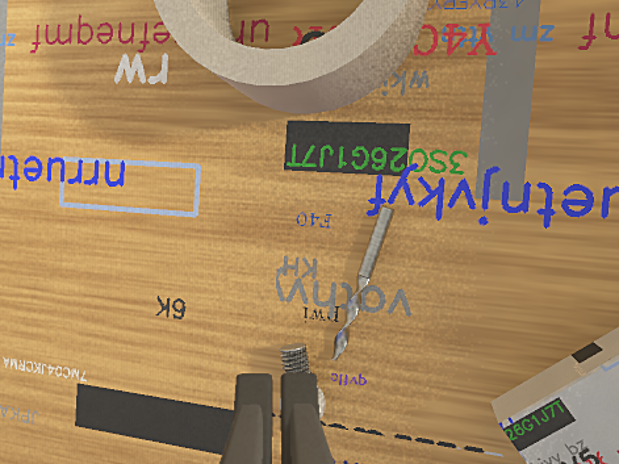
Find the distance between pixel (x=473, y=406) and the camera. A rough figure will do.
8 inches
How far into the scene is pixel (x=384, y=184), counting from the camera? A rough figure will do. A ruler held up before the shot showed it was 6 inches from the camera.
6 inches
